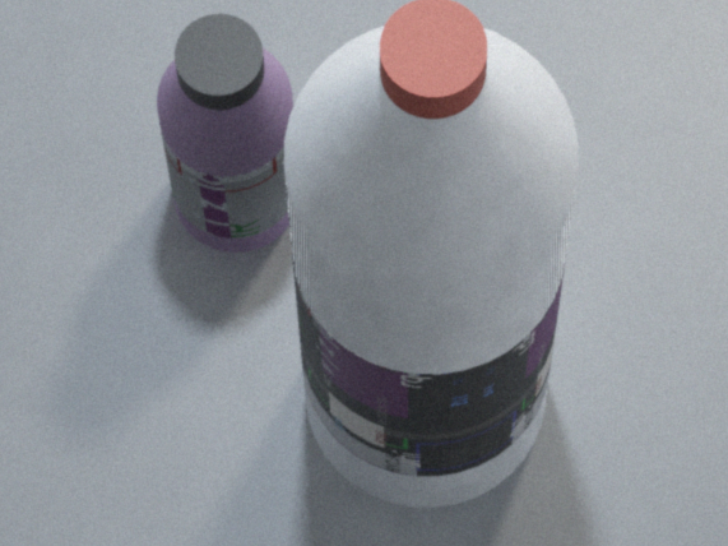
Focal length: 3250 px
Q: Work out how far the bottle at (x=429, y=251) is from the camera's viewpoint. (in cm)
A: 94.5 cm.
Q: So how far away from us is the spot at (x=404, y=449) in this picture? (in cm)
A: 110.8 cm.
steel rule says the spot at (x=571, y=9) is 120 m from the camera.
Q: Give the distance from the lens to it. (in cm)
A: Roughly 124 cm. The 120 m figure must have the wrong number or unit.
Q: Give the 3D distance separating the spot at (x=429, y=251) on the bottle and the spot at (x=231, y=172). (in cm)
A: 20.1 cm.
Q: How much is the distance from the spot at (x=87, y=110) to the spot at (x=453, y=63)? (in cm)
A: 35.8 cm.
